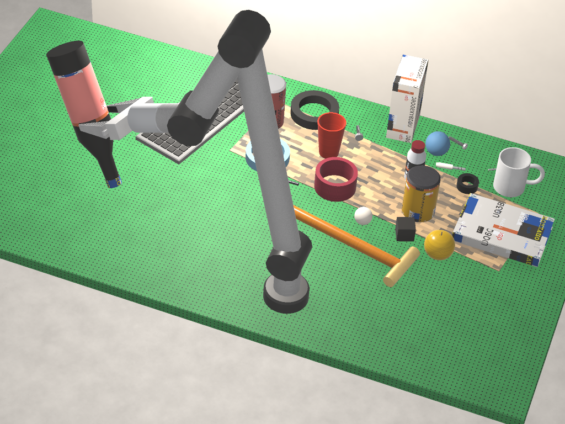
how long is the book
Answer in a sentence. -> The overall length of the book works out to 0.19 meters.
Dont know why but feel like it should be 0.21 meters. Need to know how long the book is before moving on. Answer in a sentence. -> The overall length of the book works out to 0.19 meters.
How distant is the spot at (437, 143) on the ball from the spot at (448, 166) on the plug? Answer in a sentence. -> As the crow flies, the spot at (448, 166) on the plug to the spot at (437, 143) on the ball is 0.06 meters.
